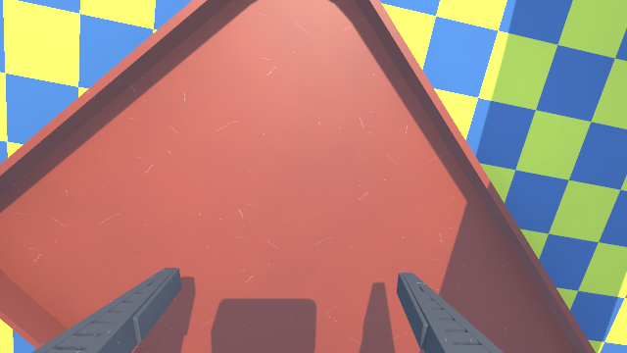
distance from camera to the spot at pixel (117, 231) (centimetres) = 12.2
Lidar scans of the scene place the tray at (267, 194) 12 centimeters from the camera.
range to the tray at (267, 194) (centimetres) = 12
